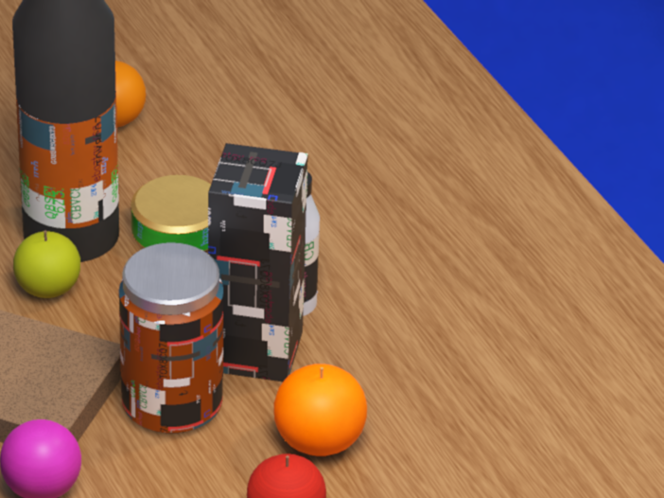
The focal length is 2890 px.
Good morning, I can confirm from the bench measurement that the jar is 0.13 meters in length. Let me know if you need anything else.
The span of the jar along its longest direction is 0.13 meters.
